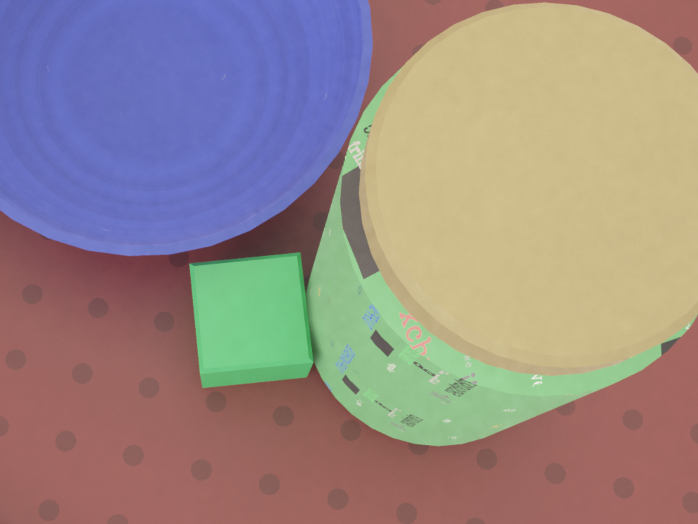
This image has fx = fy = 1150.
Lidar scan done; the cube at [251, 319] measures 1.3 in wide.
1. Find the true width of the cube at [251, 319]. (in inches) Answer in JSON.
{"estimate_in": 1.3}
